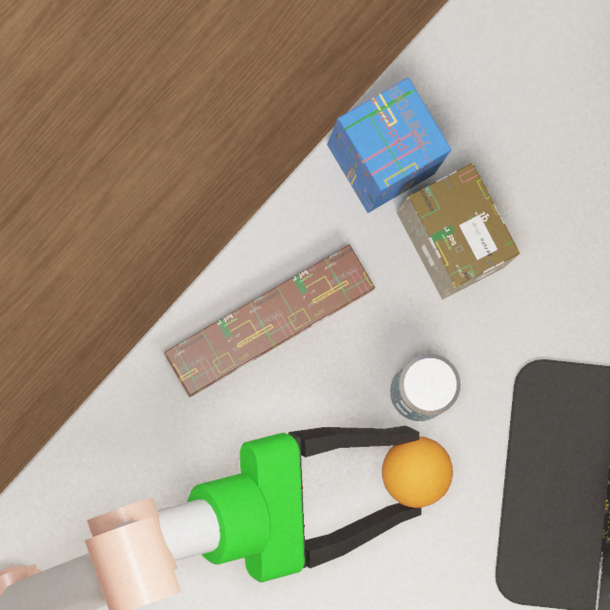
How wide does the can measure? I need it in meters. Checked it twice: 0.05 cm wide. 0.05 cm can't be right. It looks like about 0.05 m.
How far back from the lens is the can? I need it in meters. 3.34 m
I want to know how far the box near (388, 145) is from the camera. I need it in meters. 3.29 m
